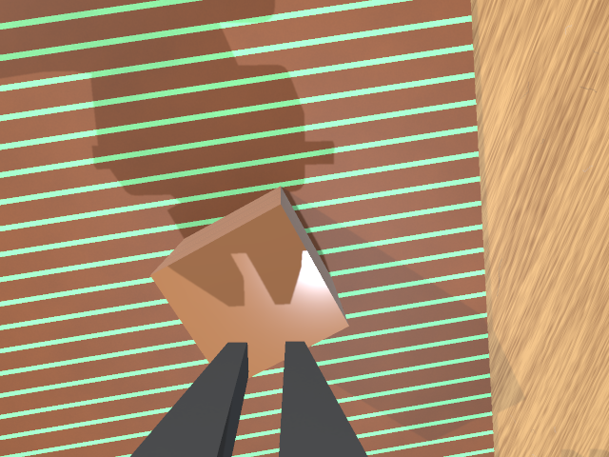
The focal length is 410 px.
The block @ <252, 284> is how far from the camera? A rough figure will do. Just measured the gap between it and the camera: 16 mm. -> About 16 centimeters, going by the photo. Is 16 mm a typo?
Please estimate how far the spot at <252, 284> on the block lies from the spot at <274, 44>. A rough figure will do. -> 11 centimeters
